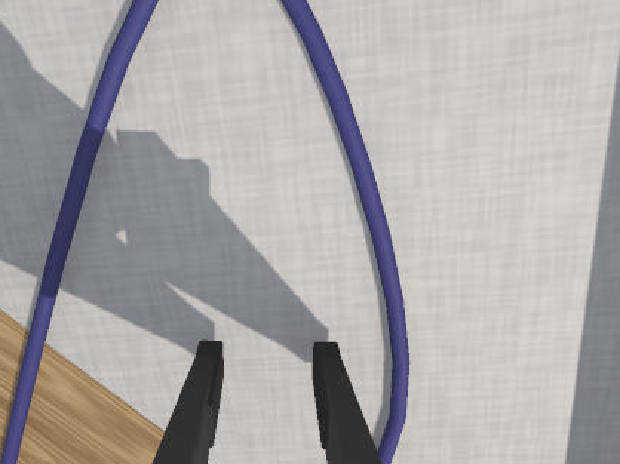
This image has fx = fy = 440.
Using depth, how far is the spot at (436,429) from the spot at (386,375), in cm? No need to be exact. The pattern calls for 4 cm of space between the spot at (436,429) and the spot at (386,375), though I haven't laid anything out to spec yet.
approximately 3 cm
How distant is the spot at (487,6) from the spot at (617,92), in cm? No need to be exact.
approximately 5 cm
